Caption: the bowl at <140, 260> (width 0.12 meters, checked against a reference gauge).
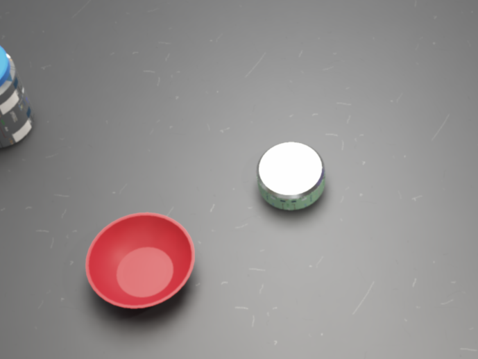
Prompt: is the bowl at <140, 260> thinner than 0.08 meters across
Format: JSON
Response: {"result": false}

